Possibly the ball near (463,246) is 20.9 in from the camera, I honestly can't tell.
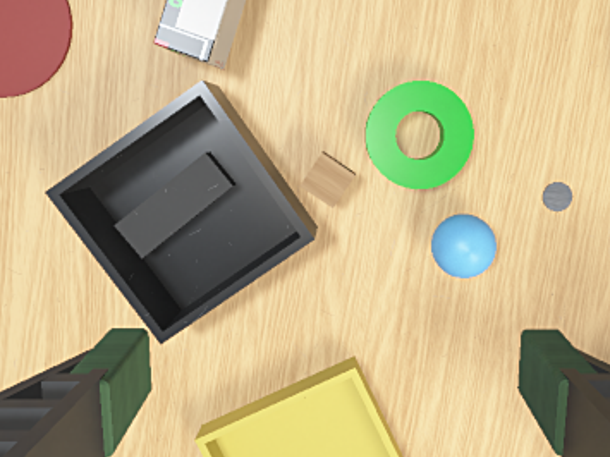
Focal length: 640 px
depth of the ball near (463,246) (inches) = 15.6
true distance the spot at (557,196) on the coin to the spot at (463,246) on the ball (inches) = 3.4
